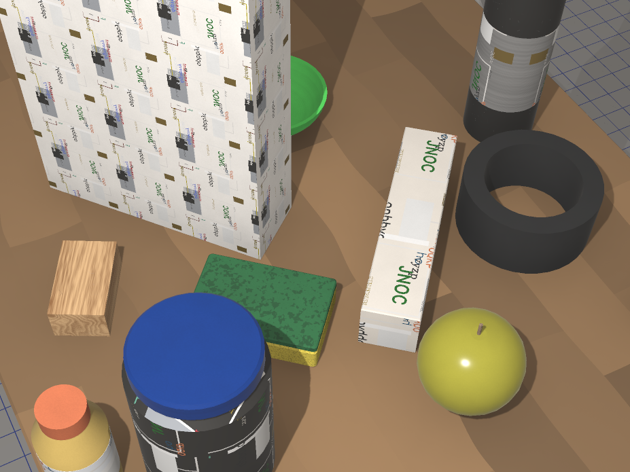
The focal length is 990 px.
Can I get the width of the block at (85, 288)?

Roughly 44 mm.

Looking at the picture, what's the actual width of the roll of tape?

Roughly 103 mm.

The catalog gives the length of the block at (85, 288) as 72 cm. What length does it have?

About 72 mm, going by the photo. Is 72 cm a typo?

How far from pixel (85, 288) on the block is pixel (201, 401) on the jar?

Roughly 217 mm.

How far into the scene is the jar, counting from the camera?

Roughly 527 mm.

